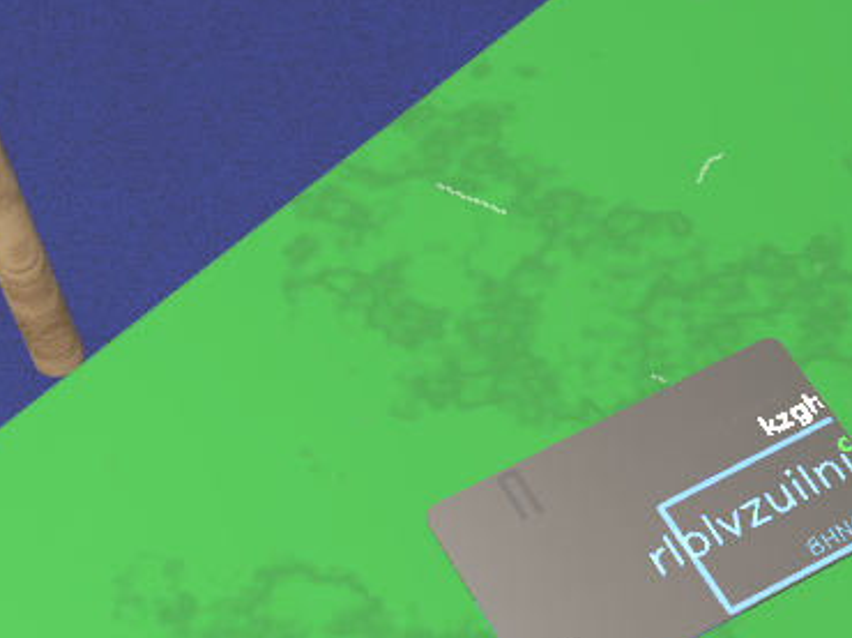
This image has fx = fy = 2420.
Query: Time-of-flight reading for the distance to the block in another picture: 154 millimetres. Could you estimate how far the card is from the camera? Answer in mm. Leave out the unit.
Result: 498
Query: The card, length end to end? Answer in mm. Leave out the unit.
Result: 86
